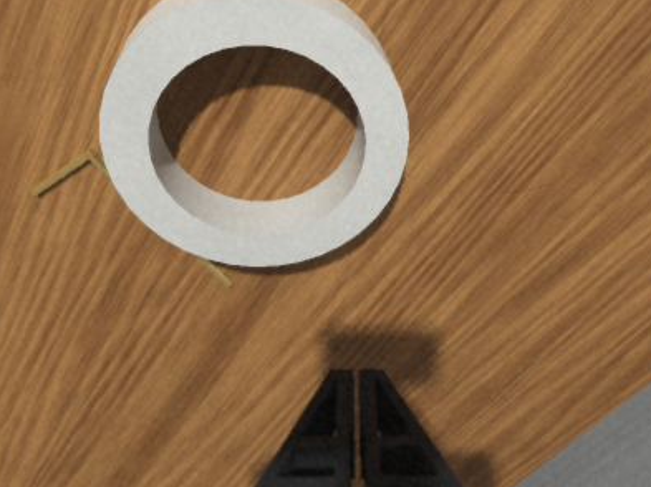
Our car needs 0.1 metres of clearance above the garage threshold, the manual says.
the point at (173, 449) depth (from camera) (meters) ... 0.37
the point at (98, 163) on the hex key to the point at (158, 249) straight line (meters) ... 0.05
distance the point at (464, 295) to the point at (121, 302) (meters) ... 0.16
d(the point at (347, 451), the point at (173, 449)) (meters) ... 0.29
